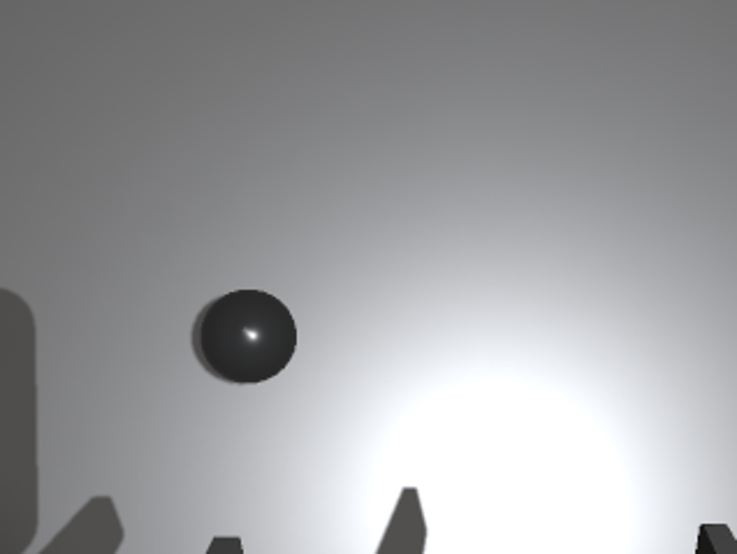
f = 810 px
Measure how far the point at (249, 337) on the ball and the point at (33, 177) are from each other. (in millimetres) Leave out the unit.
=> 139
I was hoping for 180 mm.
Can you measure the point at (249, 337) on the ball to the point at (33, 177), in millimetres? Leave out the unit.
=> 139
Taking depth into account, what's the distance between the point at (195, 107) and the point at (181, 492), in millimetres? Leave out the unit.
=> 177
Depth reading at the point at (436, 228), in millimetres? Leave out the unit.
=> 379
